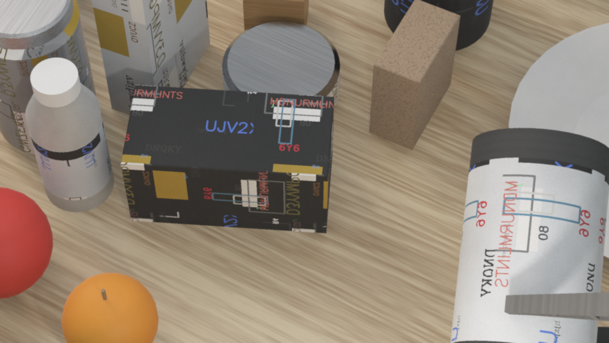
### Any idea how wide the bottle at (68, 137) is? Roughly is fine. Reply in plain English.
About 5 centimeters across.

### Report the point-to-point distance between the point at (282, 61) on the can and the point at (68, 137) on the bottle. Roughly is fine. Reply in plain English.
Roughly 18 centimeters in a straight line.

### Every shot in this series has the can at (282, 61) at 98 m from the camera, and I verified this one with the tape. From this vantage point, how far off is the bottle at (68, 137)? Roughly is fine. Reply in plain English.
It's about 88 centimeters away.

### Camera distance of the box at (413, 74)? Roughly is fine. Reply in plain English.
Its depth is about 92 centimeters.

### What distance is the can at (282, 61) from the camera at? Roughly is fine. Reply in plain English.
I think there's been a mix-up: it looks like 98 centimeters, not 98 m.

